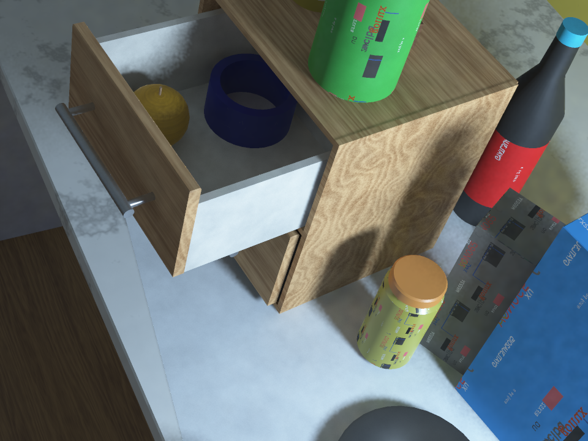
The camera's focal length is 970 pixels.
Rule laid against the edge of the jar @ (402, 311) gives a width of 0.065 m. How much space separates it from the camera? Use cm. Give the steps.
True size ≈ 6.5 cm, as given
Endpoints: (374, 298), (428, 325)
Size in the image = √((428 - 374)² + (325 - 298)²) = 60 px
Distance = focal length × true size / size in the image = 970 × 6.5 / 60 = 105.1 cm
